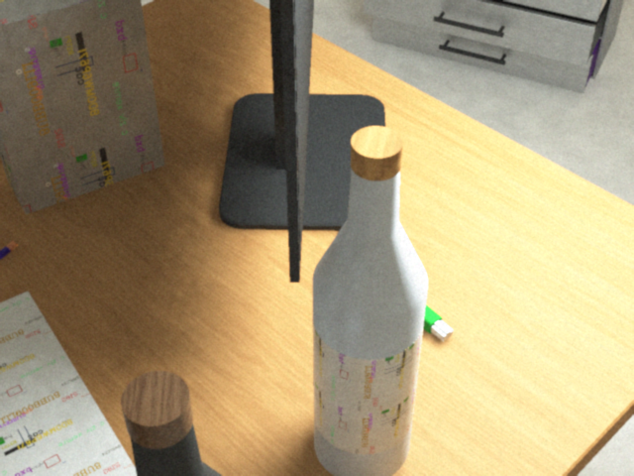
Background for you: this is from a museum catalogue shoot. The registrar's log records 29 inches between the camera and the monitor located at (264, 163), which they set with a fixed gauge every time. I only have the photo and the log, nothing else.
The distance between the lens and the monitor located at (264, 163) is 29 inches.
